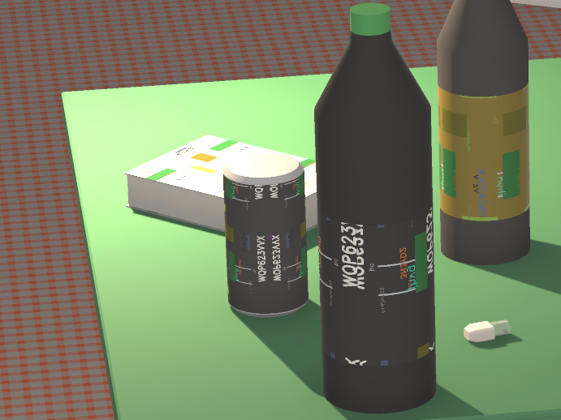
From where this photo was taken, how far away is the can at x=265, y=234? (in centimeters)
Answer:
293 centimetres
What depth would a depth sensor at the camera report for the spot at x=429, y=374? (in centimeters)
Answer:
279 centimetres
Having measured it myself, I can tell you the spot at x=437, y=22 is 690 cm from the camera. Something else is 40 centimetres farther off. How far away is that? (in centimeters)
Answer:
730 centimetres
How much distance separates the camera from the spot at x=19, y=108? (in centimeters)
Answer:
652 centimetres
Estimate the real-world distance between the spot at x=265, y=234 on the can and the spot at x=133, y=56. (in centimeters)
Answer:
372 centimetres
